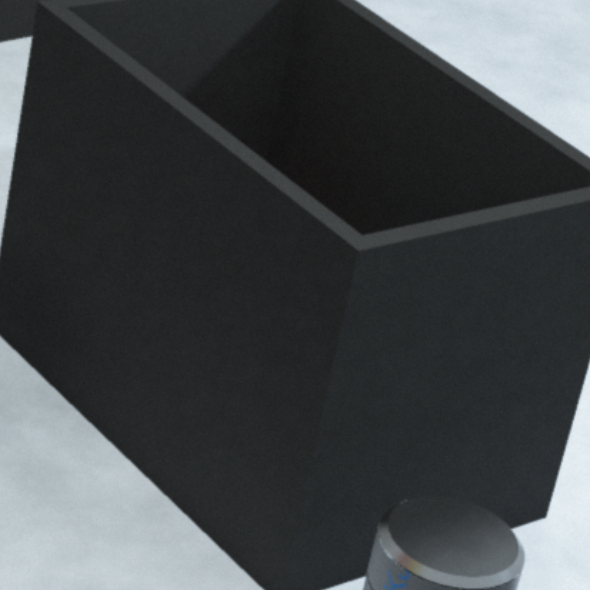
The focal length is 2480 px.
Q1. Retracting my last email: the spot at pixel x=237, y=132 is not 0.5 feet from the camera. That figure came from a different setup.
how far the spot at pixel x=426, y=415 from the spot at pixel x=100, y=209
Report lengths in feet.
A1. 0.7 feet

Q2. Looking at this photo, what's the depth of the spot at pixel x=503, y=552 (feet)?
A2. 4 feet

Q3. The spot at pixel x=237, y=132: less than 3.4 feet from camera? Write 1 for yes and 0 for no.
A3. 0

